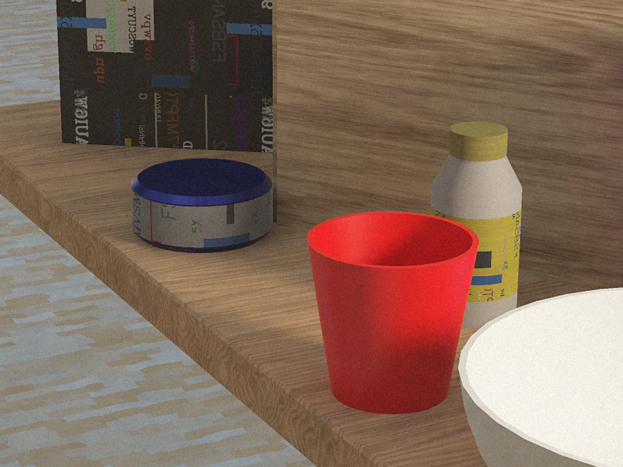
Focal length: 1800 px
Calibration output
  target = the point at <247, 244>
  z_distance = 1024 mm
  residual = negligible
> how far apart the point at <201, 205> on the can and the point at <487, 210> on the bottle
185 mm
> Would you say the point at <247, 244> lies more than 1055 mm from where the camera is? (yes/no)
no
